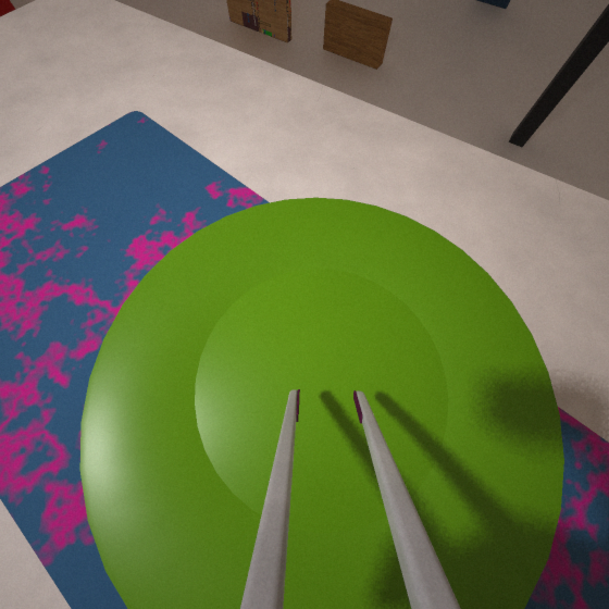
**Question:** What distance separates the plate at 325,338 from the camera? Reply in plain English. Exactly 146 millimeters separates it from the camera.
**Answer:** The depth is 146 millimeters.

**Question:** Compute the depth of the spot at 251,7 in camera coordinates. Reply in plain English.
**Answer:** It's 1520 millimeters away.

